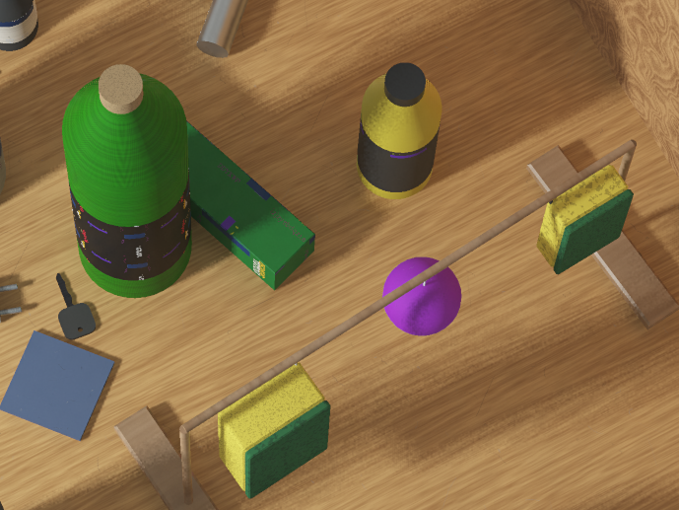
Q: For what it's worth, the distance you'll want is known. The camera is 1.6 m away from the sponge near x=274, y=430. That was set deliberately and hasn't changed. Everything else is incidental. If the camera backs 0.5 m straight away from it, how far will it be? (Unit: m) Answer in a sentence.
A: That would be 2.1 m.
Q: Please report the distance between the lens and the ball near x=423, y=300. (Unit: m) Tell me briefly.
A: 1.63 m from the camera.
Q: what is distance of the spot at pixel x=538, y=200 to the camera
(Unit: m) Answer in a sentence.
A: The camera is 1.63 m from the spot at pixel x=538, y=200.
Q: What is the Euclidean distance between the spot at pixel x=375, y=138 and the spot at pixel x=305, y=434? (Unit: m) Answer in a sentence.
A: It comes to 0.19 m.
